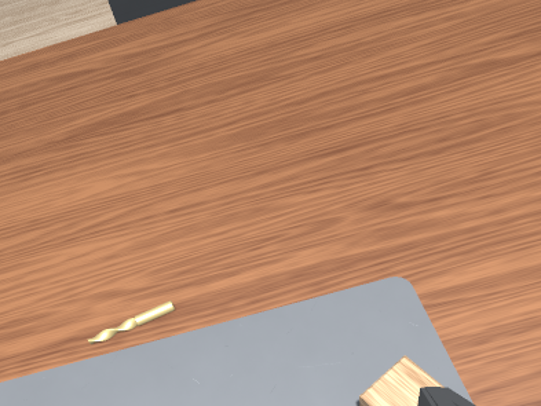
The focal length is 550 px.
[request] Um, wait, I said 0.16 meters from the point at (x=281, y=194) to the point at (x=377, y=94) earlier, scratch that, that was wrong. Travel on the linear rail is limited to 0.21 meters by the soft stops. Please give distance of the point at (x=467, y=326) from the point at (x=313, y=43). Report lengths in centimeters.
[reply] 44.7 centimetres.
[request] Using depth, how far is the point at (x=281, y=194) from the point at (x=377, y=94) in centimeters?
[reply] 18.2 centimetres.
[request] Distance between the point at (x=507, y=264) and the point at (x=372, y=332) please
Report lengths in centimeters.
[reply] 12.8 centimetres.
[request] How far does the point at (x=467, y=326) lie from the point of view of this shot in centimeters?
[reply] 44.3 centimetres.
